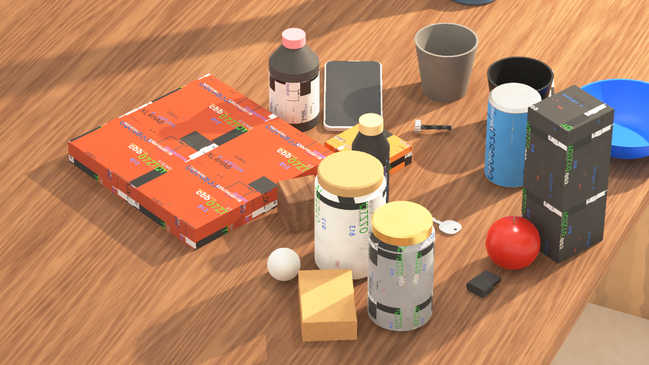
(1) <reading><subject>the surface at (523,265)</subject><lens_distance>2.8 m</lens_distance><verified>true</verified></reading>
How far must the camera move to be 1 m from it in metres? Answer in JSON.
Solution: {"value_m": 1.8}
